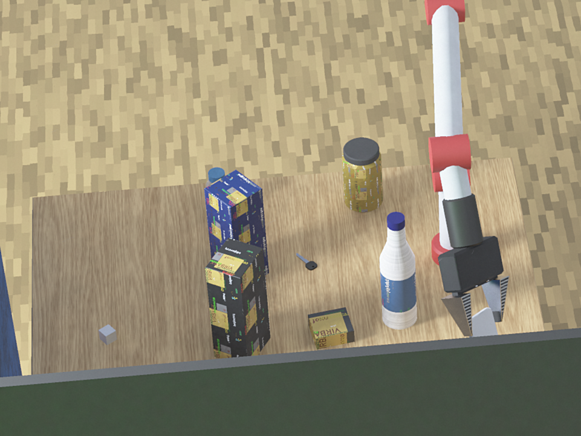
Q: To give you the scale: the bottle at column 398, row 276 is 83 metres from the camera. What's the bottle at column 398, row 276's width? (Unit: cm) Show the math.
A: 83 metres can't be right, so I'll go by the picture.
Depth ≈ 463.7 cm
Endpoints: (380, 271), (415, 269)
Size in the image = √((415 − 380)² + (271 − 269)²) = 35 px
Focal length ≈ 2750 px
Real size = depth × size in the image ÷ focal length = 463.7 × 35 ÷ 2750 = 5.9 cm
